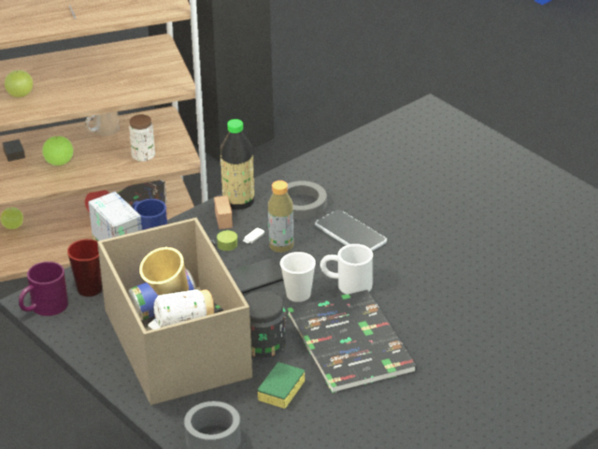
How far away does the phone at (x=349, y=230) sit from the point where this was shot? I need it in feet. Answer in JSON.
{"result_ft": 11.5}

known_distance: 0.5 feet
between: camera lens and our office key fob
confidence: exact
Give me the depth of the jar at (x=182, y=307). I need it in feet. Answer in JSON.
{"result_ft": 10}

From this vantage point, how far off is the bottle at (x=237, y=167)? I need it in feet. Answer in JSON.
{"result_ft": 11.6}

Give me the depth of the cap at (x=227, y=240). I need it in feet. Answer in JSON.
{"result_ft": 11.4}

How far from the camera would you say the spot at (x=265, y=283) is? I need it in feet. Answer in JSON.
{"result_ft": 11.1}

